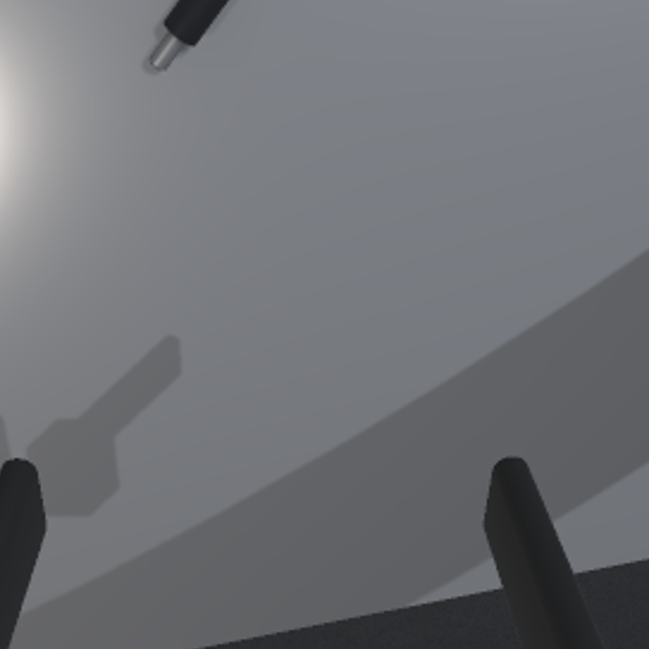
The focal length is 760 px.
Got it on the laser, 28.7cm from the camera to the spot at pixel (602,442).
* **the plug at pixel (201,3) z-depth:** 18.2cm
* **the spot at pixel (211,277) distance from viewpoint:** 23.9cm
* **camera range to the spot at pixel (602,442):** 28.7cm
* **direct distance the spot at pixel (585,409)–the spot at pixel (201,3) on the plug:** 18.8cm
